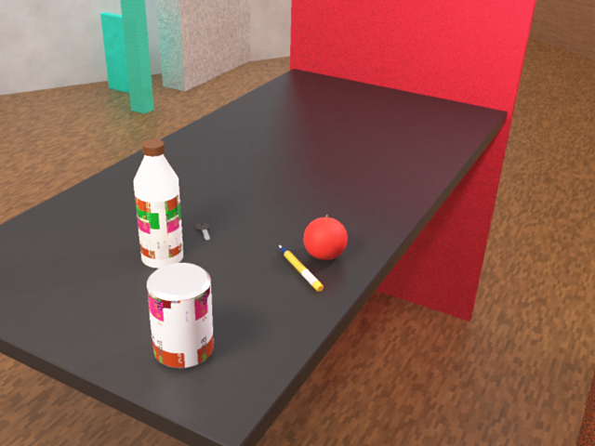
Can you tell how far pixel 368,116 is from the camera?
It's roughly 155.7 centimetres from the lens.

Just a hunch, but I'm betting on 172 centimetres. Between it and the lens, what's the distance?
Looks like 155.7 centimetres.

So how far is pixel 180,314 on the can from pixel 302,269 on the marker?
Around 26.2 centimetres.

